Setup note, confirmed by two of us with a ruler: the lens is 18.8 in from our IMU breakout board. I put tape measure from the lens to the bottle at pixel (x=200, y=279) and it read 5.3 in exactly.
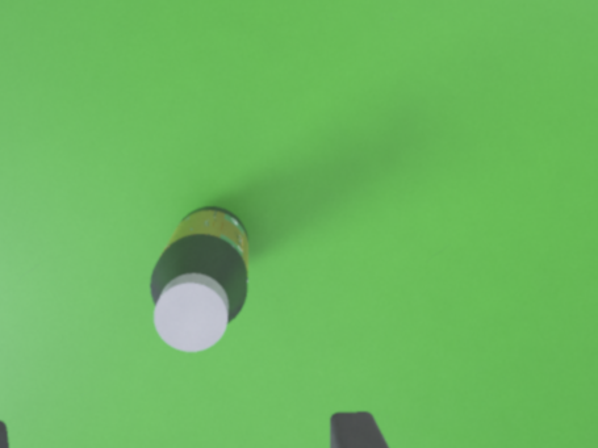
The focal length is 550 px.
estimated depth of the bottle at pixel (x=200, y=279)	5.3 in
